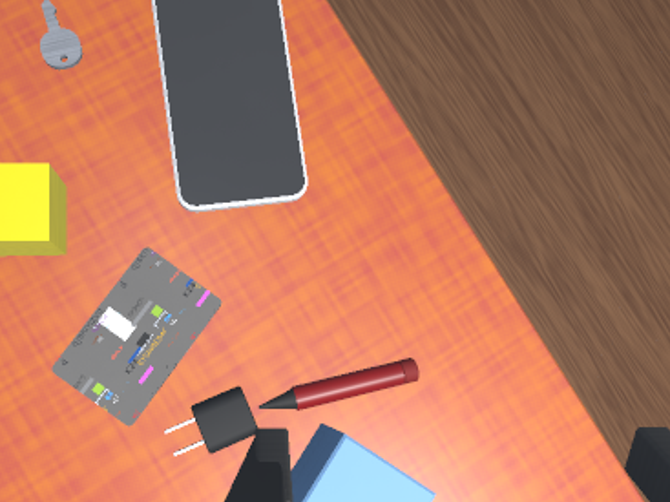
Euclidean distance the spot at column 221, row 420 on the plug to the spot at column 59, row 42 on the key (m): 0.231
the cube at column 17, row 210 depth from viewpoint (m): 0.306
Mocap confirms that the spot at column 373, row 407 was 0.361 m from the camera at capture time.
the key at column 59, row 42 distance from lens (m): 0.361
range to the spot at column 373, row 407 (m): 0.361
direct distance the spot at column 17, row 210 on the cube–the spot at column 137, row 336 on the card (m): 0.09
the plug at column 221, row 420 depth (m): 0.321
